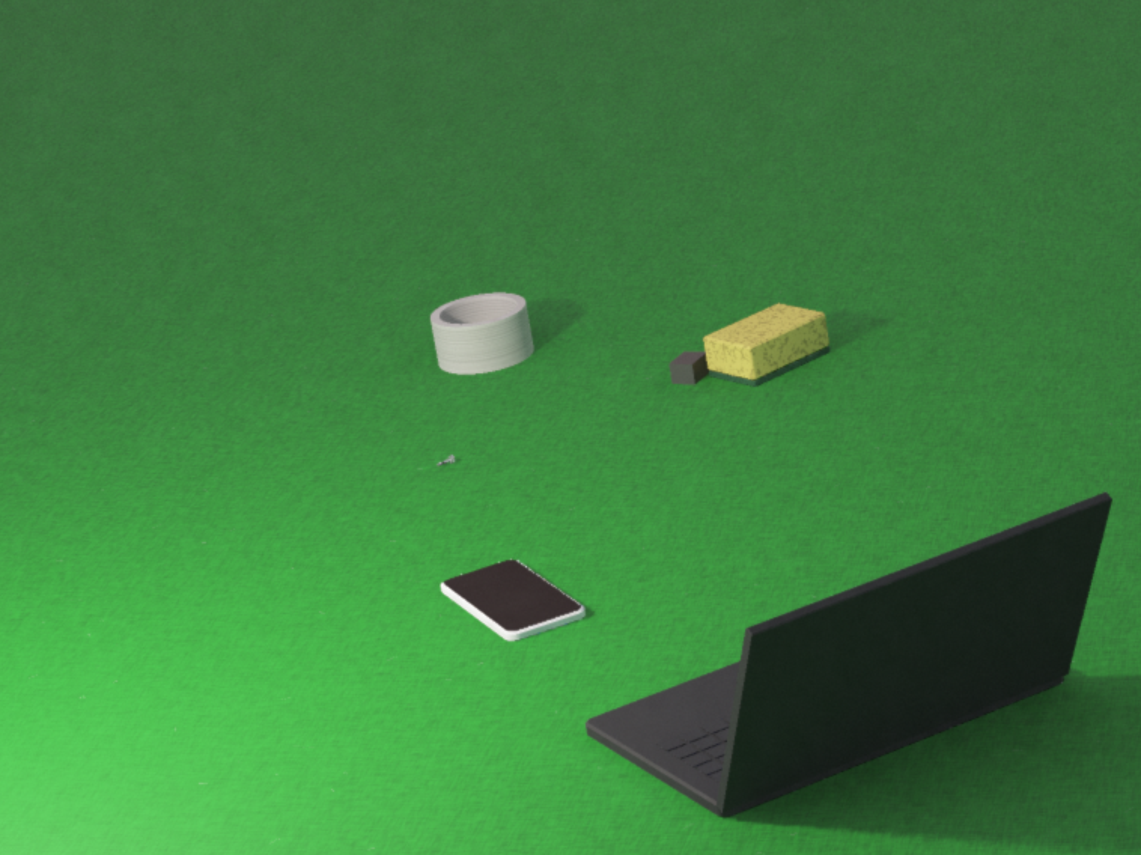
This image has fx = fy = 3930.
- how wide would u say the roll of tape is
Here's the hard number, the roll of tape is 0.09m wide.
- 0.09m
